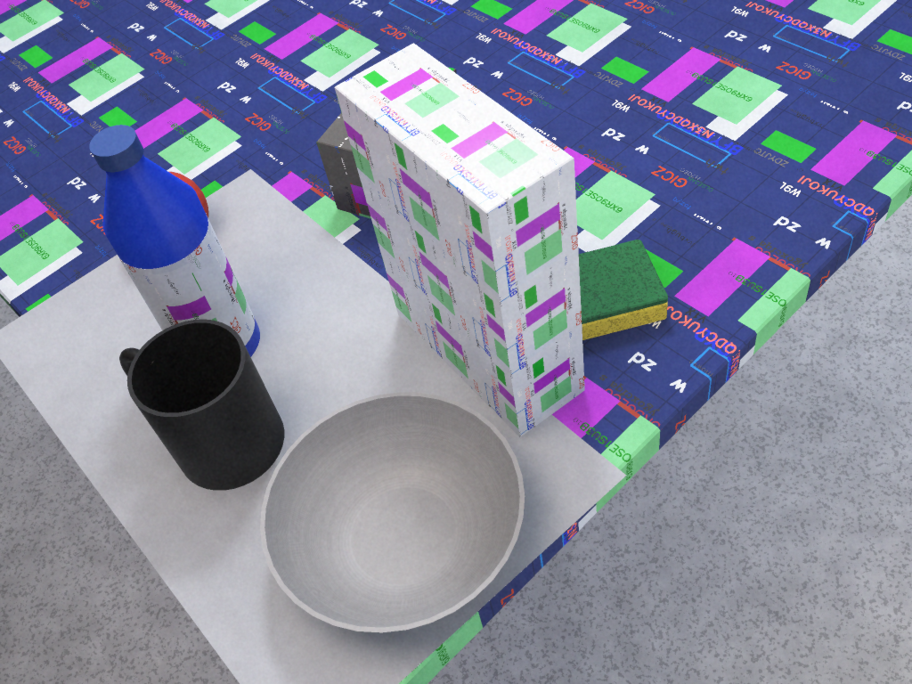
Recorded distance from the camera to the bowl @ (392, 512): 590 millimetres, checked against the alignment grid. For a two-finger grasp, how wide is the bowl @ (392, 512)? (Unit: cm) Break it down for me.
Distance from the camera ≈ 59.0 cm, as given
Opposite edges: (260, 528), (524, 495)
Apparent span = √((524 - 260)² + (528 - 495)²) = 266 px
Focal length ≈ 960 px
Real span = distance from the camera × apparent span / focal length = 59.0 × 266 / 960 = 16.3 cm
